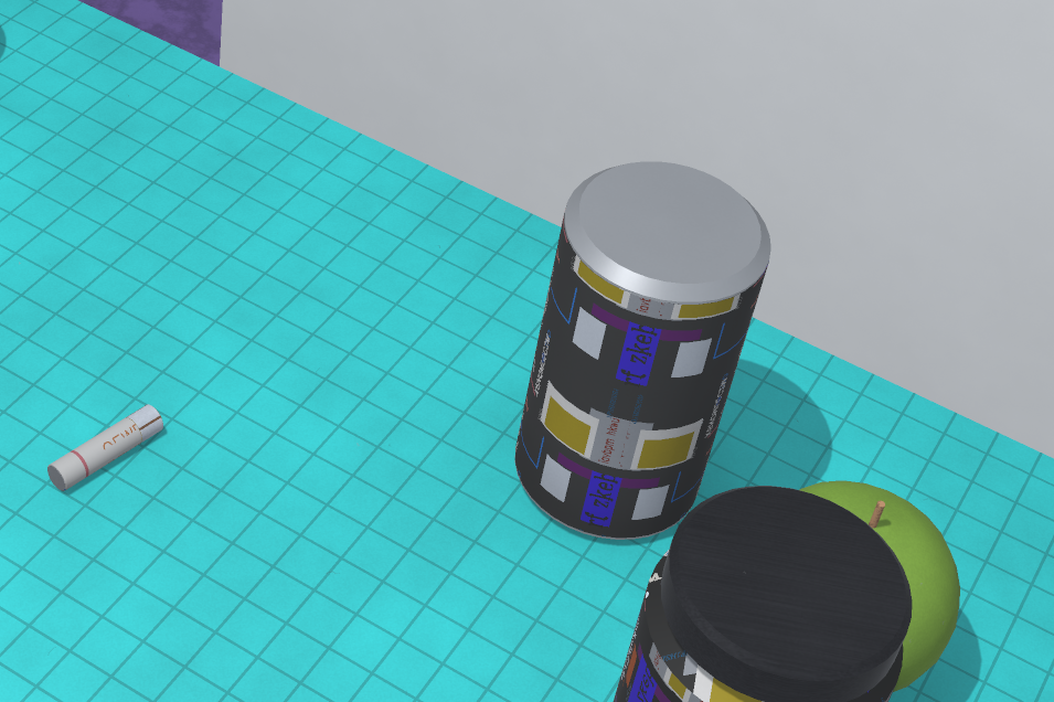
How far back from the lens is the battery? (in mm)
682
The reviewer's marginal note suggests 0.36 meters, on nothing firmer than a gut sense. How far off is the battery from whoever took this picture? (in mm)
682
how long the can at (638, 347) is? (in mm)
132
